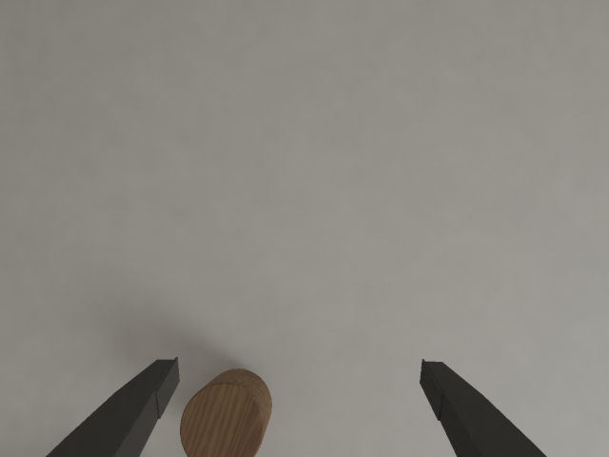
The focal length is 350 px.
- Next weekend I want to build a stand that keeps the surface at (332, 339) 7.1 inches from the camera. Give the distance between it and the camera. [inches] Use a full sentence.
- The range from the camera to the surface at (332, 339) is 9.7 inches.
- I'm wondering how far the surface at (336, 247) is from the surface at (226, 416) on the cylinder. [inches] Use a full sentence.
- The surface at (226, 416) on the cylinder and the surface at (336, 247) are 5.1 inches apart.
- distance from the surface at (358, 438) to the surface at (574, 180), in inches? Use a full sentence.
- The direct distance between the surface at (358, 438) and the surface at (574, 180) works out to 9.8 inches.
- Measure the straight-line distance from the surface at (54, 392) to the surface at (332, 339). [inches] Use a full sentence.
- The vector from the surface at (54, 392) to the surface at (332, 339) has a length of 7.7 inches.
